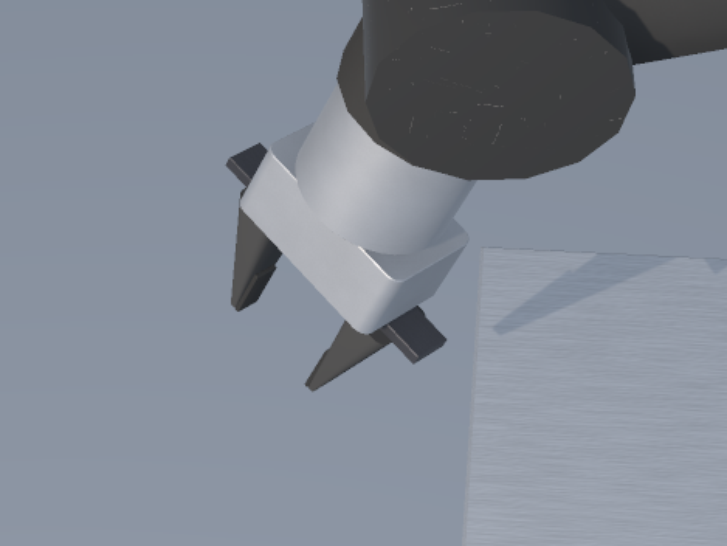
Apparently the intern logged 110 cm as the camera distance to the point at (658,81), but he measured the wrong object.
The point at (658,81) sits 246.9 cm from the camera.
